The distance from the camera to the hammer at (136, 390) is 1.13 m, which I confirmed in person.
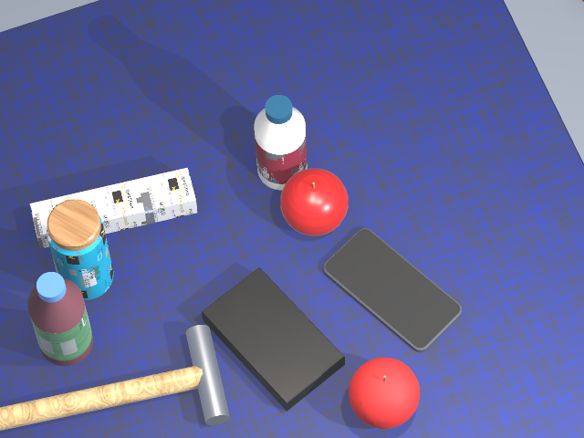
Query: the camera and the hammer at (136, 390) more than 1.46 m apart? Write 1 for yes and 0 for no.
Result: 0
